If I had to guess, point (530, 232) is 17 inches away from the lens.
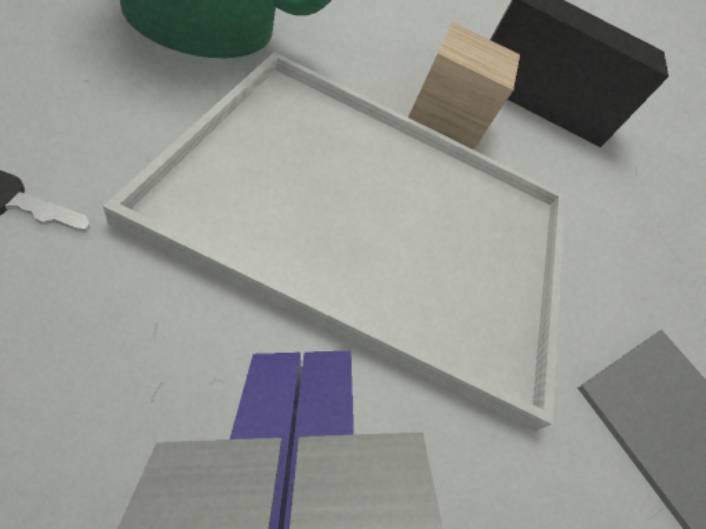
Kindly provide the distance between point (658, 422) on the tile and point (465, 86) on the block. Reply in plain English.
I'd say 7 inches.
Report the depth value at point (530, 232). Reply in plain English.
Roughly 9 inches.
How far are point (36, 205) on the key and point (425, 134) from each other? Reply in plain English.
approx 7 inches
